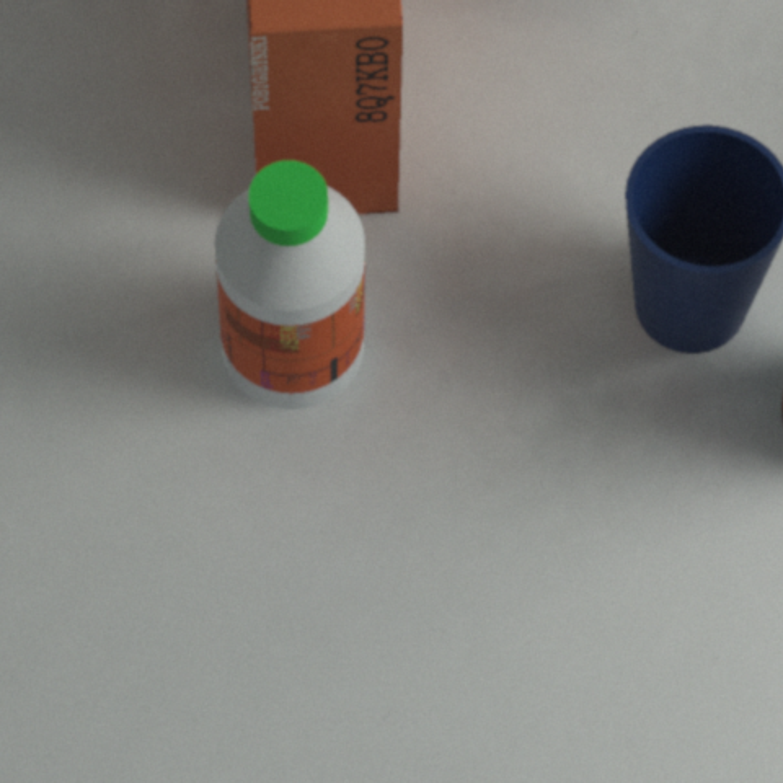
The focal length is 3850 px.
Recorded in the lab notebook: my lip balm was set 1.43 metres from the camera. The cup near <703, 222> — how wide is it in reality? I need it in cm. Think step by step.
Distance from the camera ~ 148.9 cm
Opposite edges: (625, 202), (767, 270)
Size in pixels = sqrt((767 - 625)**2 + (270 - 202)**2) = 157 px
Actual size = distance from the camera * size in pixels / focal length = 148.9 * 157 / 3850 = 6.1 cm
